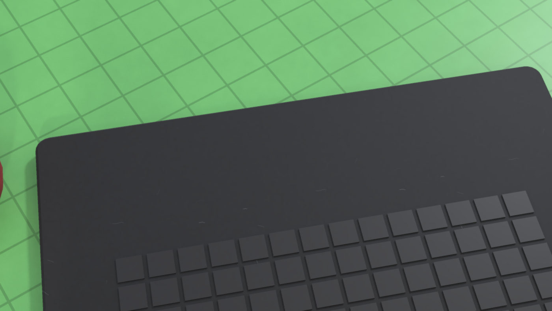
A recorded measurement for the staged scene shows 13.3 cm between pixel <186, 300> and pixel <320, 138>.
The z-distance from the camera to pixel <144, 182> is 51.2 cm.
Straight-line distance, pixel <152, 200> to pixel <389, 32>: 20.8 cm.
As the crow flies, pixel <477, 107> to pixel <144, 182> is 21.5 cm.
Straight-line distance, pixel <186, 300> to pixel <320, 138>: 13.3 cm.
